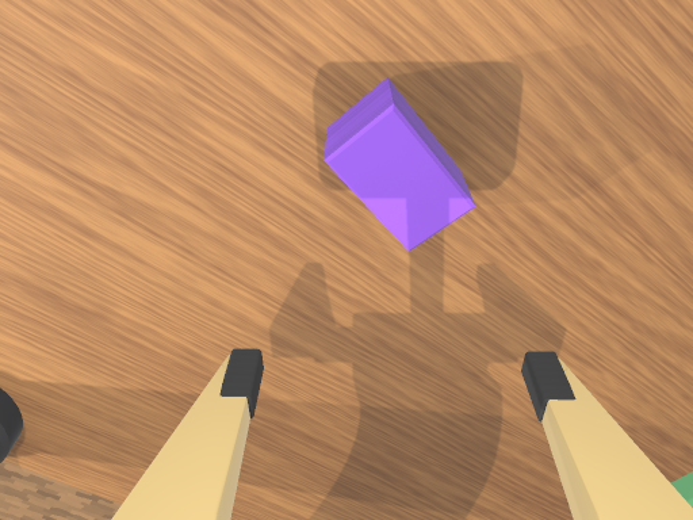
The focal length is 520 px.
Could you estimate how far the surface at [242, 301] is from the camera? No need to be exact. Roughly 0.29 meters
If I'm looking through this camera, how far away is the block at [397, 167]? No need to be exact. Roughly 0.21 meters
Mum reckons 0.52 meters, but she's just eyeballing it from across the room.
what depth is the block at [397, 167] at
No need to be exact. Roughly 0.21 meters
